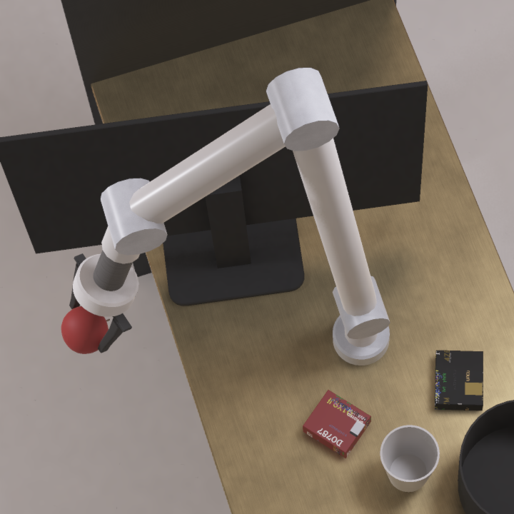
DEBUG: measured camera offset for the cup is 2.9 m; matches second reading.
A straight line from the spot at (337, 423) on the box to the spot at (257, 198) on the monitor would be 0.37 m long.
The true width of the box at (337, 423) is 0.08 m.
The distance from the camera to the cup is 2.9 m.
